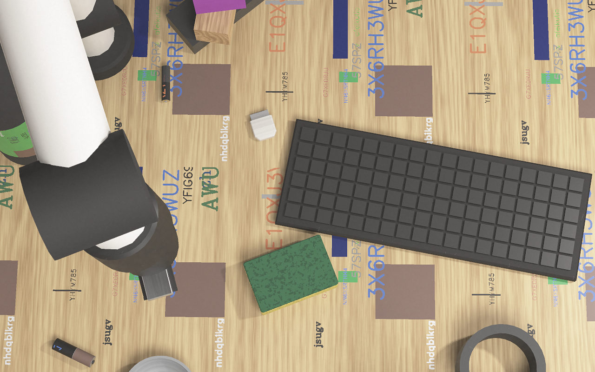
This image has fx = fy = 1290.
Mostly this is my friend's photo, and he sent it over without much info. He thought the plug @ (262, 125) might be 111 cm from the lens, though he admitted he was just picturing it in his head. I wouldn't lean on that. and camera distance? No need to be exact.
155 cm.
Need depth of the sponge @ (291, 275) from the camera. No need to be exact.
149 cm.
